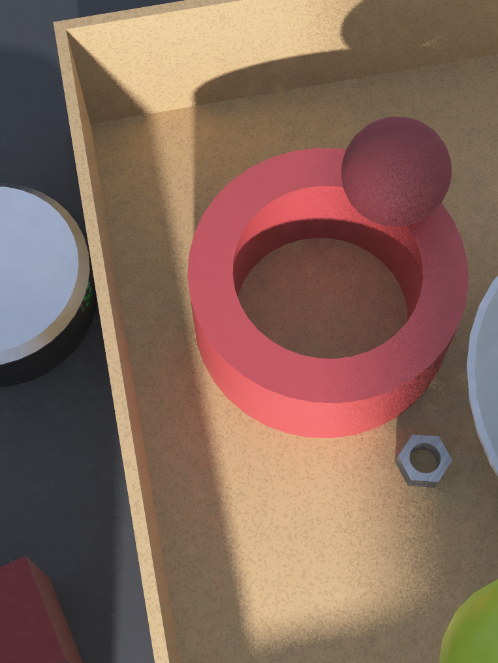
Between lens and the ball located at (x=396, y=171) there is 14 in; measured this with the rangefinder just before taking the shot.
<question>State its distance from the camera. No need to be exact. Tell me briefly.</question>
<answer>The depth of the ball located at (x=396, y=171) is 14 in.</answer>
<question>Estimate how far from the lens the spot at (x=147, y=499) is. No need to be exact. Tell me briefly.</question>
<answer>Relative to the camera, the spot at (x=147, y=499) sits at a depth of 14 in.</answer>
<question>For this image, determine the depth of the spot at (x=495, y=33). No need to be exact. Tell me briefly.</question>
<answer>Relative to the camera, the spot at (x=495, y=33) sits at a depth of 18 in.</answer>
